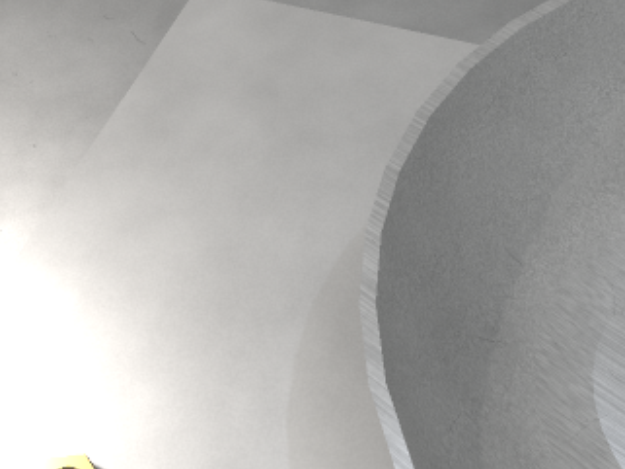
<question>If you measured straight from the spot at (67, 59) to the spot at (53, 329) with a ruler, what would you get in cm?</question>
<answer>10.9</answer>
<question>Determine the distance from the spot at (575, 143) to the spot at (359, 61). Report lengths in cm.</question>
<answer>7.5</answer>
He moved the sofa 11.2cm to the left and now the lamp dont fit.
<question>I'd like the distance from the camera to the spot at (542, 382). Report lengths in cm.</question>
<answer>18</answer>
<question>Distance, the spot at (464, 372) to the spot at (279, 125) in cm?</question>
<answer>10</answer>
